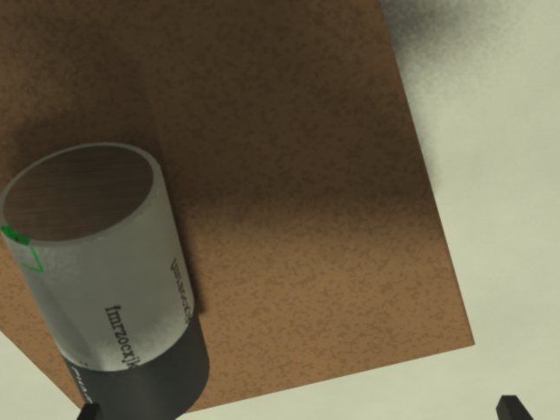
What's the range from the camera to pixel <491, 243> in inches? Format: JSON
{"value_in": 9.8}
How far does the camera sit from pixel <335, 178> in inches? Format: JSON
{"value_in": 5.8}
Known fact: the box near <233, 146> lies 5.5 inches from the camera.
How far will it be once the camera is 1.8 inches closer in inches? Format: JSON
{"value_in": 3.7}
